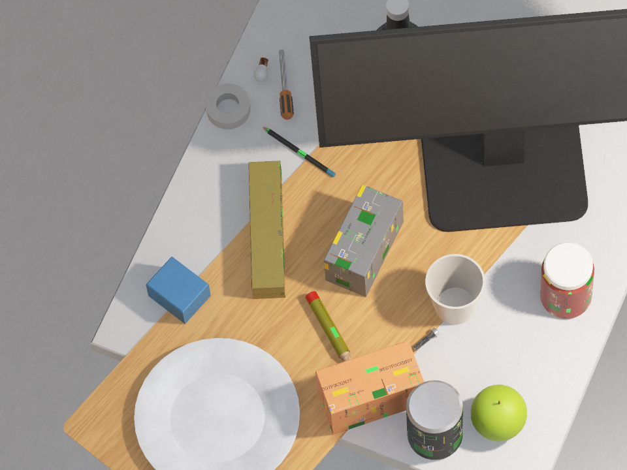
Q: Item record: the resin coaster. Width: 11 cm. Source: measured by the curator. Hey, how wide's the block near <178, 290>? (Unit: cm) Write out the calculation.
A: Distance: about 436.7 cm
Endpoints: (156, 273), (200, 306)
Span in the image = sqrt((200 - 156)^2 + (306 - 273)^2) = 55 px
Focal length: about 3230 px
True span = distance * span in the image / focal length = 436.7 * 55 / 3230 = 7.4 cm
